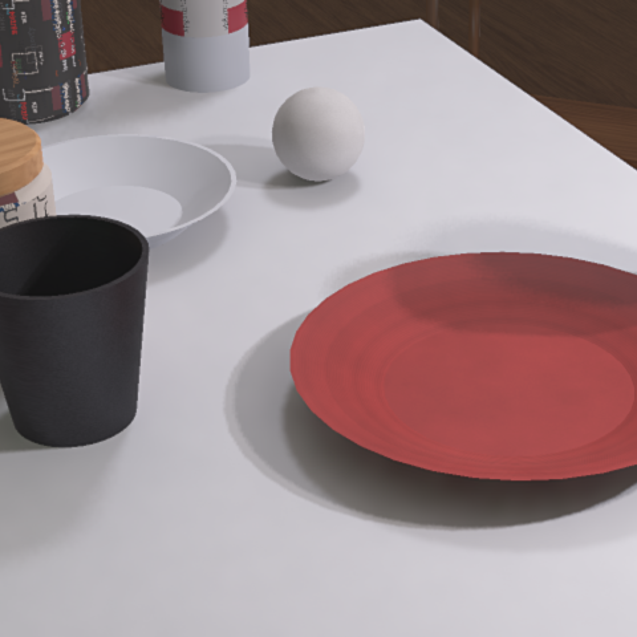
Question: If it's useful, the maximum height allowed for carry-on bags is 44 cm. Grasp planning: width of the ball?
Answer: That'd be about 5 cm.

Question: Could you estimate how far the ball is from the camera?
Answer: Its depth is about 98 cm.

